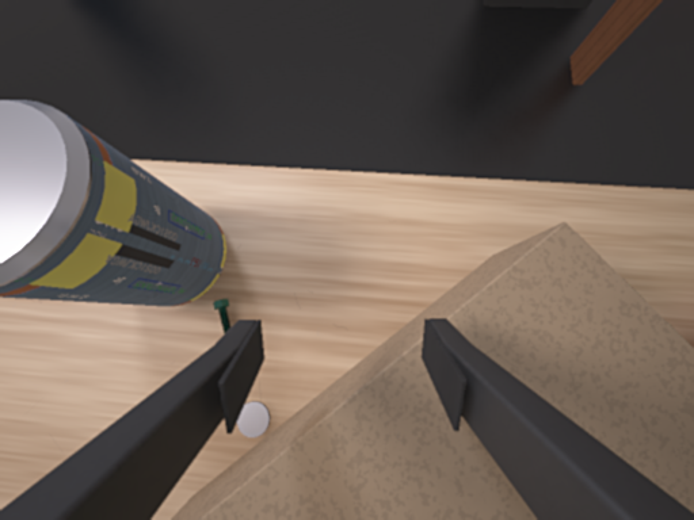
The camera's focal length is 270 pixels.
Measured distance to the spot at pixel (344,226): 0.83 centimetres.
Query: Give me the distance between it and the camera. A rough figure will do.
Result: That 0.83 centimetres doesn't fit this picture. I'd estimate 20 centimetres.
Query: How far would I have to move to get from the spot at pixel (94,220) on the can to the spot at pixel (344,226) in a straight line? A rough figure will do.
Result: 14 centimetres
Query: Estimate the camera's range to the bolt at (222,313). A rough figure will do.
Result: 18 centimetres
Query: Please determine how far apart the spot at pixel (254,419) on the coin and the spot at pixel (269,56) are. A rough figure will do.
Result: 160 centimetres
